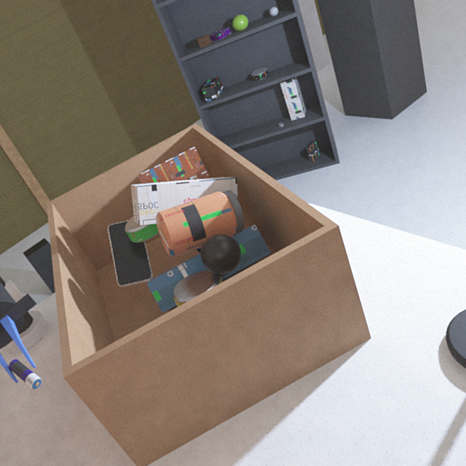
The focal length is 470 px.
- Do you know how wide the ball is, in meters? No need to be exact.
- 0.06 m
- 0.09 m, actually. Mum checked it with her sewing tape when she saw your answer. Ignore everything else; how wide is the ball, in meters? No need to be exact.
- 0.09 m
